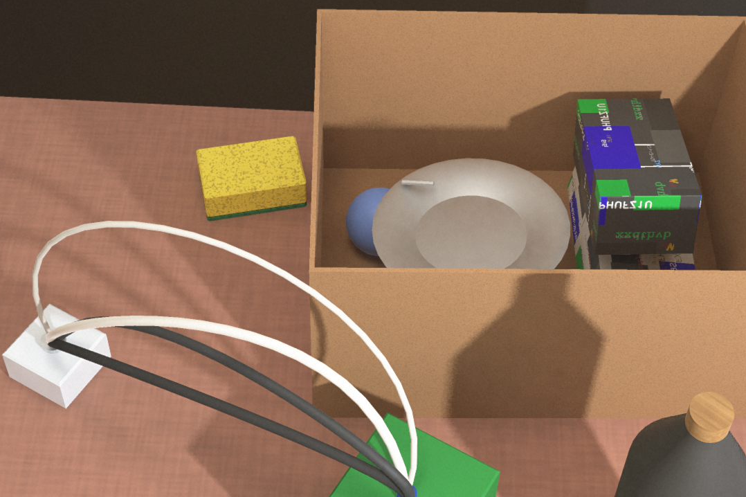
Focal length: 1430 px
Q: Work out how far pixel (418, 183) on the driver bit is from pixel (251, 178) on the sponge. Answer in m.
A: ~0.18 m
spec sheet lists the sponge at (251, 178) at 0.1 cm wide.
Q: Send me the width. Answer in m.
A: I think there's been a mix-up: it looks like 0.1 m, not 0.1 cm.
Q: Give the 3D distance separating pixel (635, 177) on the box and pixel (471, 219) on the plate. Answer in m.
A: ~0.16 m
